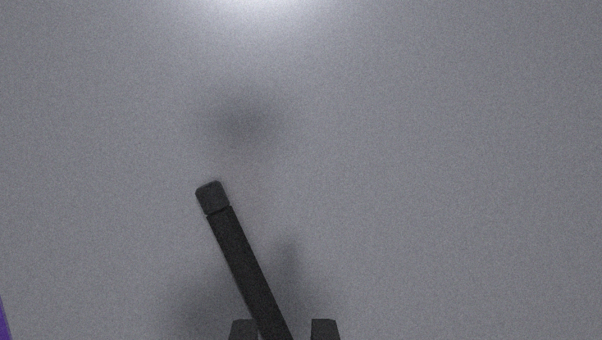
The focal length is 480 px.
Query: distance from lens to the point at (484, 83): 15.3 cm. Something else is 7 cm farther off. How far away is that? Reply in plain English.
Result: That comes to 22.3 cm.
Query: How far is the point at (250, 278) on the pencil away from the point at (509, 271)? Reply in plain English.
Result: The distance from the point at (250, 278) on the pencil to the point at (509, 271) is 8.6 cm.
